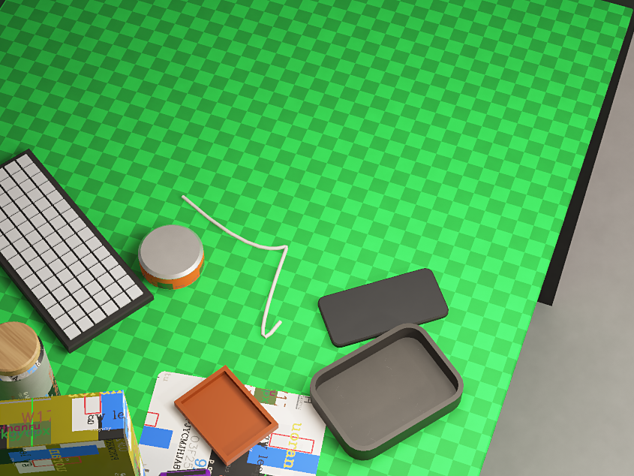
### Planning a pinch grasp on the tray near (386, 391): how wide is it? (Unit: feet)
Approx. 0.6 ft.

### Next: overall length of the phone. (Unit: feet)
Approx. 0.5 ft.

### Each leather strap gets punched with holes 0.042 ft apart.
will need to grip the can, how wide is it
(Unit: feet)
Approx. 0.3 ft.

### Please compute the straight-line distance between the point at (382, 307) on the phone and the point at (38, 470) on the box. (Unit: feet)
Approx. 1.8 ft.

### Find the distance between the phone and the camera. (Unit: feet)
Approx. 5.8 ft.

